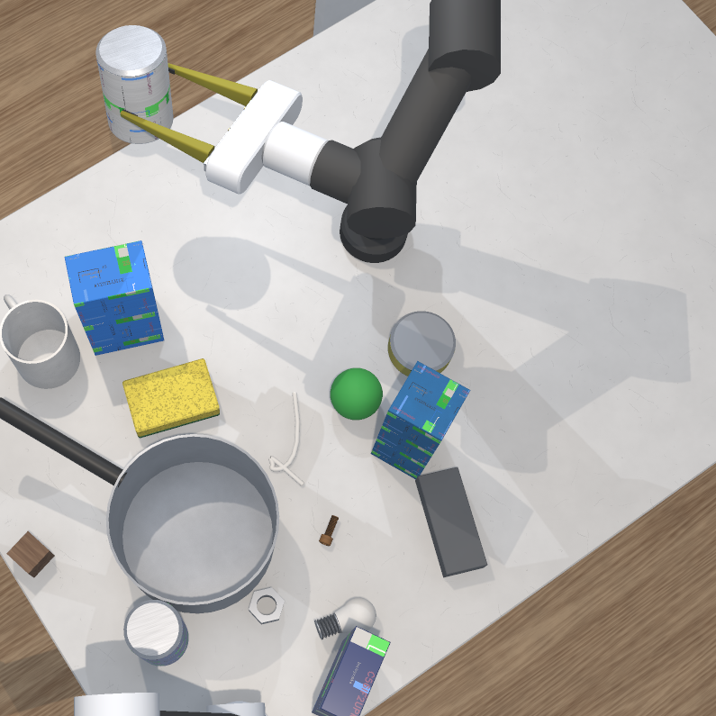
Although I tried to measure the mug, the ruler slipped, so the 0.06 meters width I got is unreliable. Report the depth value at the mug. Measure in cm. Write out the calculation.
Real span ≈ 8.7 cm
Edges: (6, 353), (67, 323)
Apparent span = √((67 - 6)² + (353 - 323)²) = 68 px
Focal length ≈ 1080 px
Depth = focal length · real span / apparent span = 1080 · 8.7 / 68 = 138.2 cm
